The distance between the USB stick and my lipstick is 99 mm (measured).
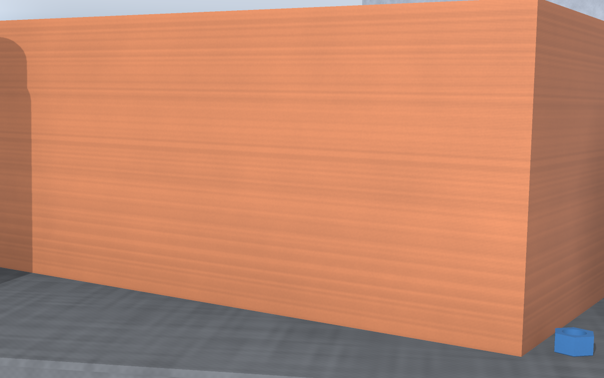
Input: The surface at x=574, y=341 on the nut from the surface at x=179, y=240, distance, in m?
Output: roughly 0.166 metres
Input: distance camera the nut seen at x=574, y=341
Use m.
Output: roughly 0.305 metres
